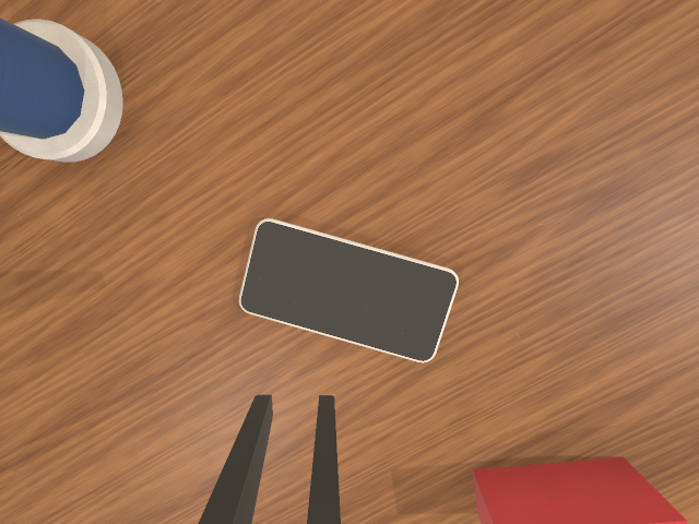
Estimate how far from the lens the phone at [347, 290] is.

0.275 m

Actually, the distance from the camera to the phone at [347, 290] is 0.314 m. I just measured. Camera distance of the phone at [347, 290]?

0.314 m

